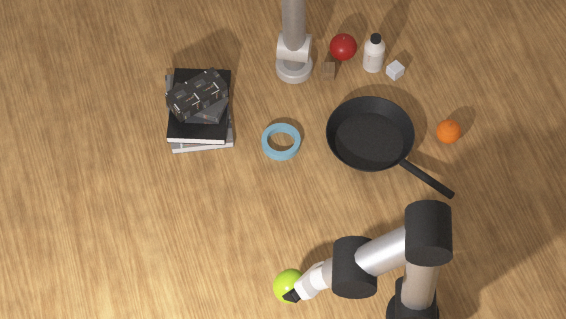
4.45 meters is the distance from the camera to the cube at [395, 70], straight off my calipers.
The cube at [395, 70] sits 4.45 meters from the camera.
